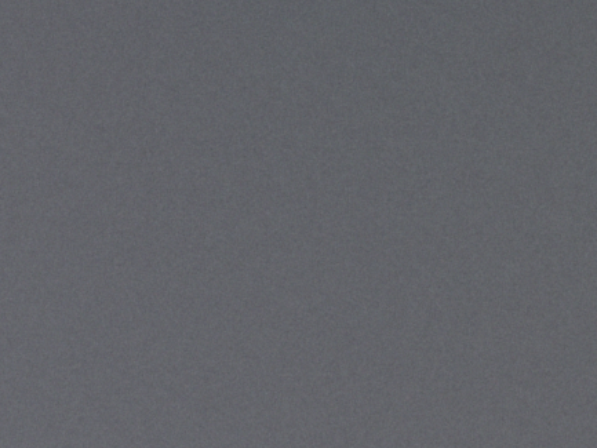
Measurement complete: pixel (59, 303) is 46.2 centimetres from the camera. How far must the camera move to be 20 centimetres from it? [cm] 26.2
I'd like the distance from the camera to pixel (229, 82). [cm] 48.6
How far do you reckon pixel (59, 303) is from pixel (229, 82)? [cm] 5
